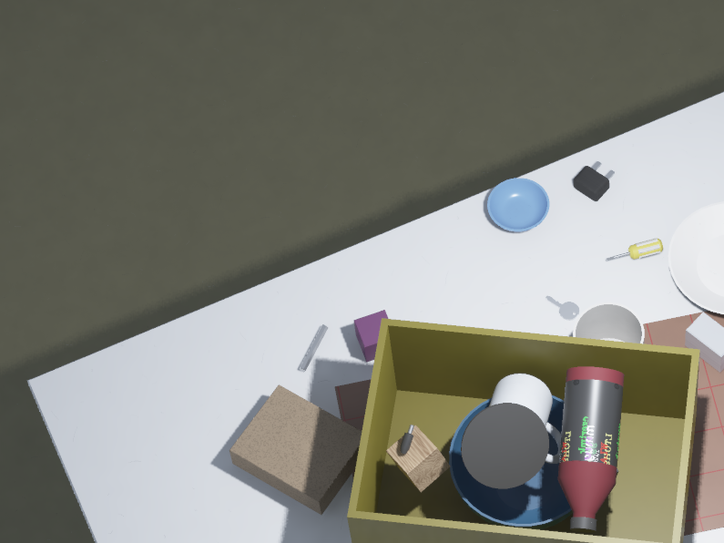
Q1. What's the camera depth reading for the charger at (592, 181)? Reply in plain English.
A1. 3.6 m or so.

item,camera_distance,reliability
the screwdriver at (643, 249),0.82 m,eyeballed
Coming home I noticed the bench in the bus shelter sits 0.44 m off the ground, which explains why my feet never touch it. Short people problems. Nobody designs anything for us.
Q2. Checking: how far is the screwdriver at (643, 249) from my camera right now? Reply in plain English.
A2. Estimated at 3.55 m.

